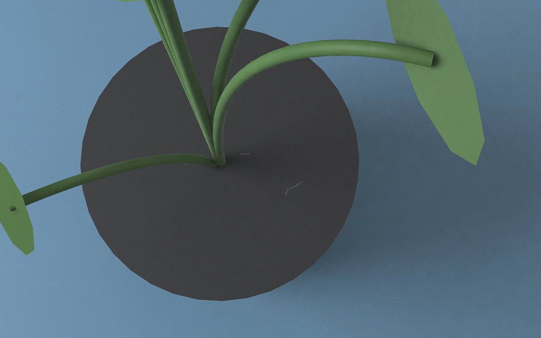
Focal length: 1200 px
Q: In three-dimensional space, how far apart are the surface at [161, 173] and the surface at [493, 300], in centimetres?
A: Around 19.1 cm, point to point.
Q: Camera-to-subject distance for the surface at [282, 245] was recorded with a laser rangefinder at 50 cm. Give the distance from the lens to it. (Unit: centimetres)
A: 50 cm, as you mentioned.
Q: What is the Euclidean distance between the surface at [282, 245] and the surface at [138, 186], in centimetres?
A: 6.5 cm
